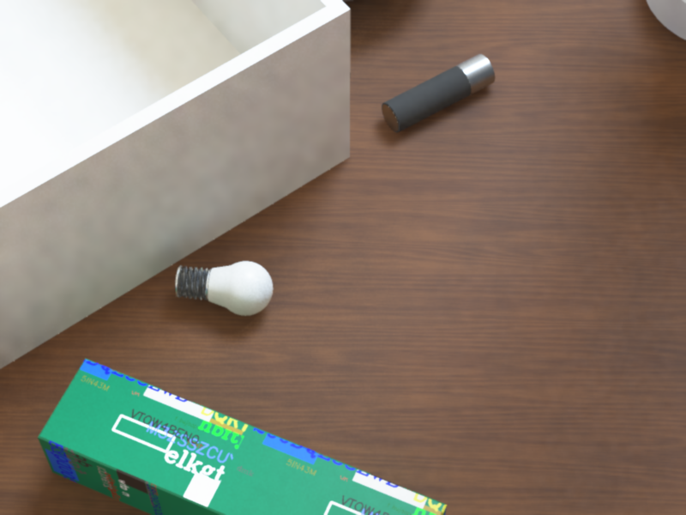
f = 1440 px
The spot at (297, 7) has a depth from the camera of 72.4 cm.
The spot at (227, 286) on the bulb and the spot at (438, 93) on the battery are 16.9 cm apart.
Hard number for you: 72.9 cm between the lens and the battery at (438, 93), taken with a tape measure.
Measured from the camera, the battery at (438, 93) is 72.9 cm away.
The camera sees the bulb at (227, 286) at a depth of 66.1 cm.
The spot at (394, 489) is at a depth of 59.1 cm.
